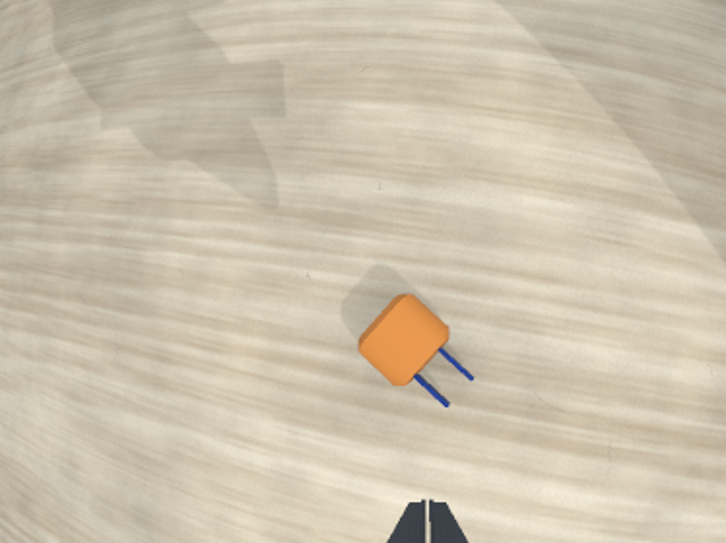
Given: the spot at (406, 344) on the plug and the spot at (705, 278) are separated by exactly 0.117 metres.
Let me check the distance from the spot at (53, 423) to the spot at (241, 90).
0.201 metres.

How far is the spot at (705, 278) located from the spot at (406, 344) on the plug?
0.117 metres.

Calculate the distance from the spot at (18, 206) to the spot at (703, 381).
0.375 metres.

